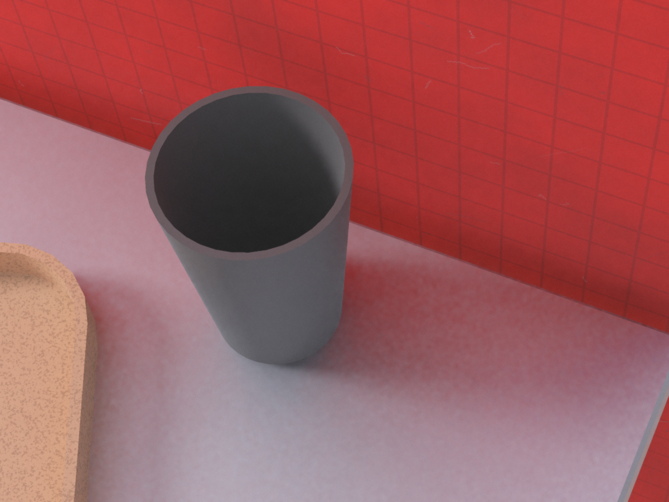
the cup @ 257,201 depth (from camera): 598 mm
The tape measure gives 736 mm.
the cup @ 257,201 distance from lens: 736 mm
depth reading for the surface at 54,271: 752 mm
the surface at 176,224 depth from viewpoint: 687 mm
